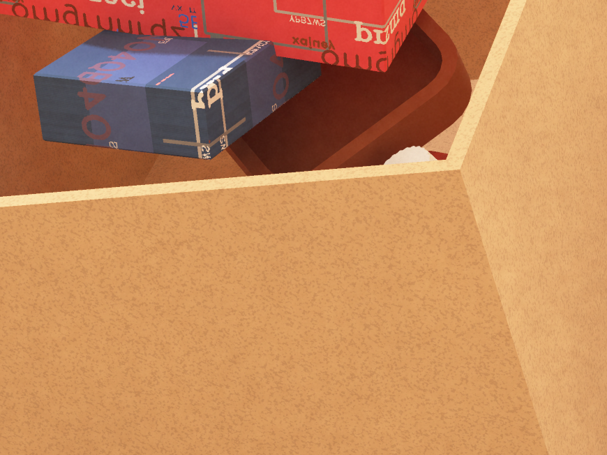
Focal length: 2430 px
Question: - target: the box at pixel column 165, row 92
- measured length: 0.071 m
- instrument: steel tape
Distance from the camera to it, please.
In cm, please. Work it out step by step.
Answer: True size ≈ 7.1 cm (as stated)
Edges: (35, 86), (285, 103)
Size in pixels = √((285 - 35)² + (103 - 86)²) = 251 px
Distance = focal length · true size / size in pixels = 2430 · 7.1 / 251 = 68.7 cm
